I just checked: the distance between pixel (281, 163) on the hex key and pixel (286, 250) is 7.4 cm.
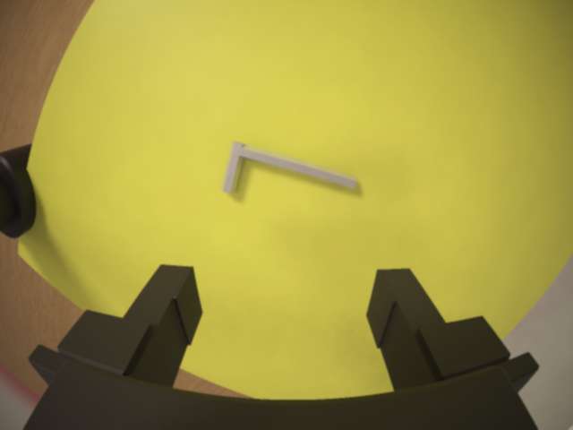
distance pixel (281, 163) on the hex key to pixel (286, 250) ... 7.4 cm
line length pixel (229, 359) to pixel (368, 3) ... 36.9 cm
